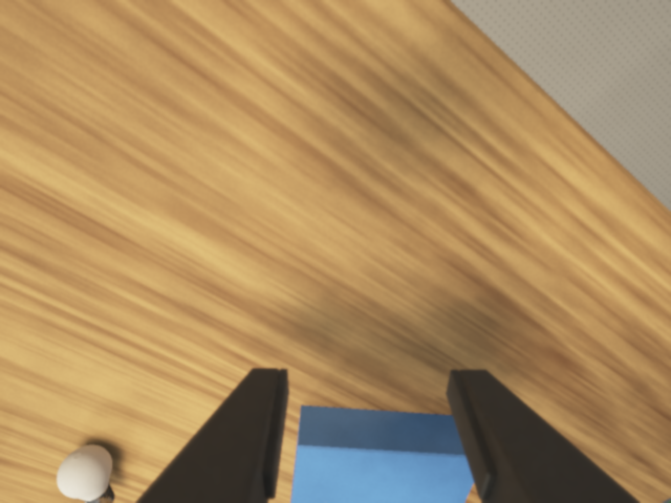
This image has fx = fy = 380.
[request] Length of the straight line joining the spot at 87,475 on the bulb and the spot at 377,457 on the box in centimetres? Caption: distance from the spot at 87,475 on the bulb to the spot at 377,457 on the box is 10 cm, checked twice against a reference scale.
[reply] 10 cm
